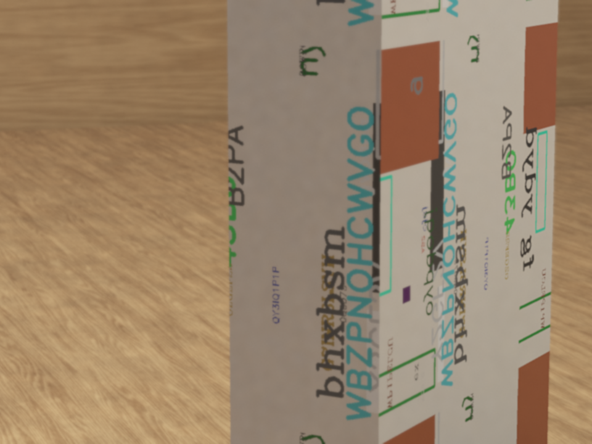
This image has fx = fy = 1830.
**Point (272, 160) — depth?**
41 centimeters.

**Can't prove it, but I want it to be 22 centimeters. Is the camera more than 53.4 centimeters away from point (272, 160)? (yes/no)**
No.

